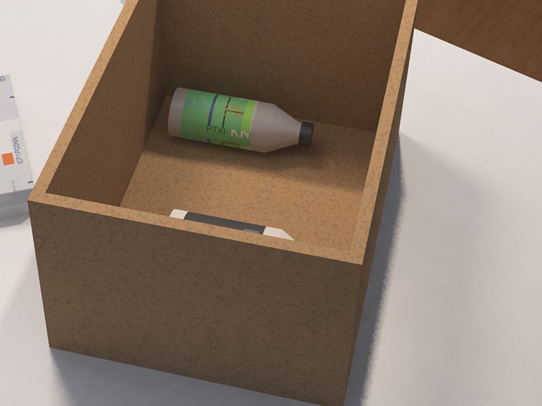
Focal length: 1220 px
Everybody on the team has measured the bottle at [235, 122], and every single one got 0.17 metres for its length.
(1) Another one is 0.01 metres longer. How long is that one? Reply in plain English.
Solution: That comes to 0.18 metres.
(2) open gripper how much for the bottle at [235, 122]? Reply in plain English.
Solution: 0.06 metres wide.
